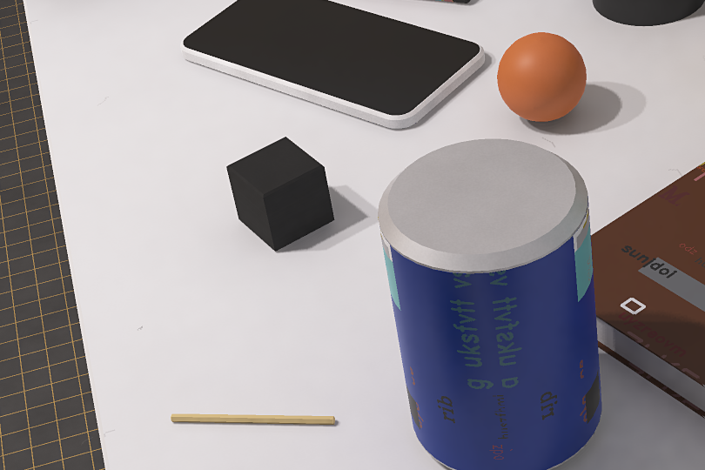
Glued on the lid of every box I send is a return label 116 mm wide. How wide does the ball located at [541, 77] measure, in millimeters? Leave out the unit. 42
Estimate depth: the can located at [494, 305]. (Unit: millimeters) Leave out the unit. 545
